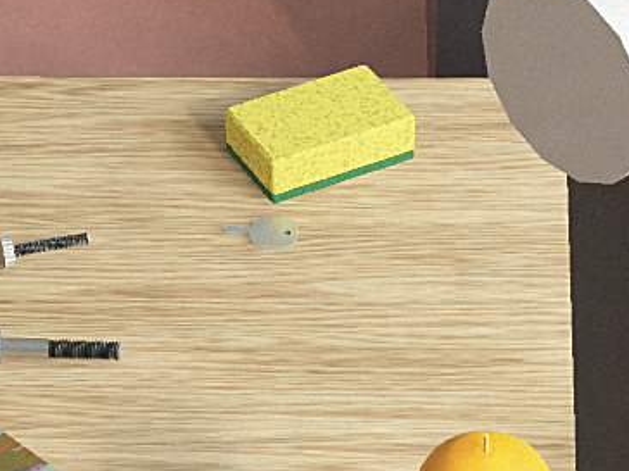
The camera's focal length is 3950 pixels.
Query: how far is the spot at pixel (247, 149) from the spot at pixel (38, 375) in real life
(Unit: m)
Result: Approximately 0.22 metres.
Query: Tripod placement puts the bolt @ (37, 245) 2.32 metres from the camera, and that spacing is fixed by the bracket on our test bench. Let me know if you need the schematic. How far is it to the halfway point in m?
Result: 1.16 metres.
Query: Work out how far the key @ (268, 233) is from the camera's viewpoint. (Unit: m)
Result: Approximately 2.34 metres.
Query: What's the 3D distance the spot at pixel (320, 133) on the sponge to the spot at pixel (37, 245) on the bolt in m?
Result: Approximately 0.19 metres.
